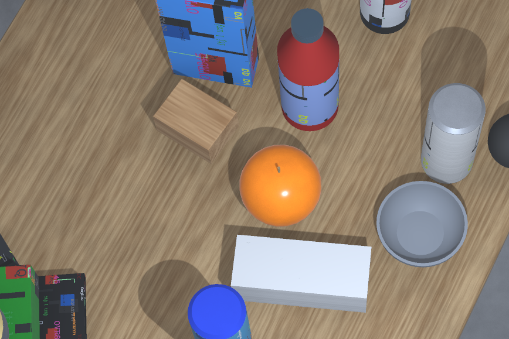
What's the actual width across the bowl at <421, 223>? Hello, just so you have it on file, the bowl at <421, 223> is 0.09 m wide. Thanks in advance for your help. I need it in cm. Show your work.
Real size ≈ 9.0 cm (from the question)
So the width is 9.0 cm.
